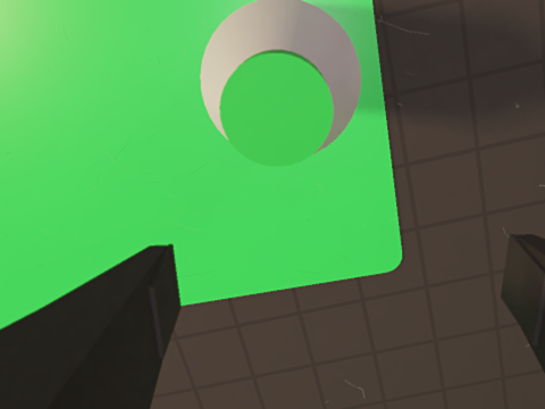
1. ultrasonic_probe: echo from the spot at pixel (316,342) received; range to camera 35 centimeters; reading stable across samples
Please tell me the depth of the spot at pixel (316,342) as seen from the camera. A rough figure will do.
35 centimeters.
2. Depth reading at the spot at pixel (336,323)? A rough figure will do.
The camera is 34 centimeters from the spot at pixel (336,323).
